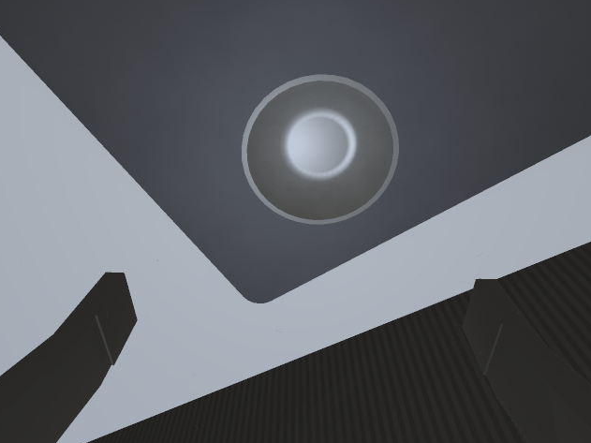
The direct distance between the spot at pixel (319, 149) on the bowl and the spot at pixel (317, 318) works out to 0.141 metres.
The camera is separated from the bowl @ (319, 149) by 0.239 metres.
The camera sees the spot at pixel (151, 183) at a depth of 0.255 metres.
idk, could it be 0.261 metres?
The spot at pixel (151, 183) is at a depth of 0.255 metres.
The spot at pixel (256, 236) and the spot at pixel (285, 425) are 0.403 metres apart.
